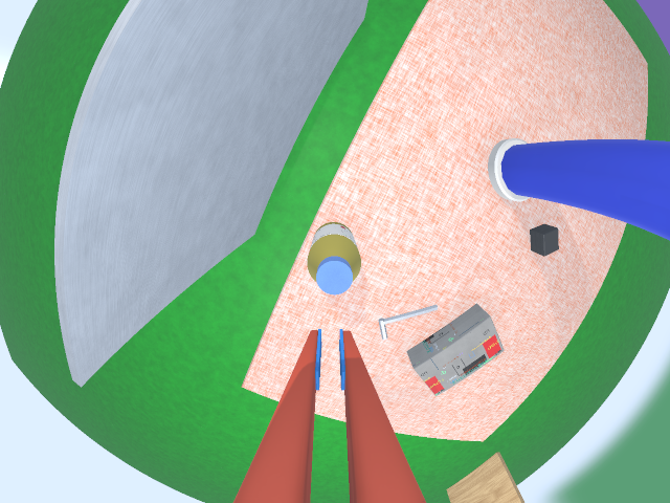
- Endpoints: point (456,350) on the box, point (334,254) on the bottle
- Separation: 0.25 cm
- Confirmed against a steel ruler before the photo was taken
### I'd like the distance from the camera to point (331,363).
0.386 meters

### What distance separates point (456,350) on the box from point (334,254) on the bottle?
It looks closer to 0.25 meters, so I'd double-check that 0.25 cm.

